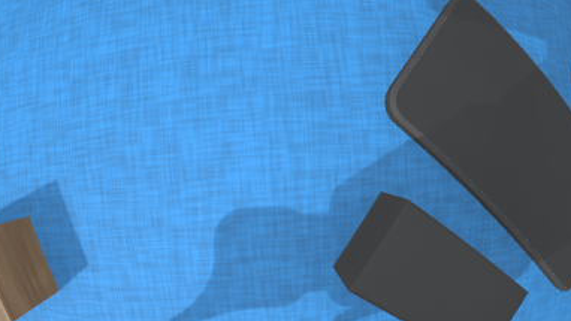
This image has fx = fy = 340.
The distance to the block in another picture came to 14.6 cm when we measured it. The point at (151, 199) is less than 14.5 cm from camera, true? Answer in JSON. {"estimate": true}
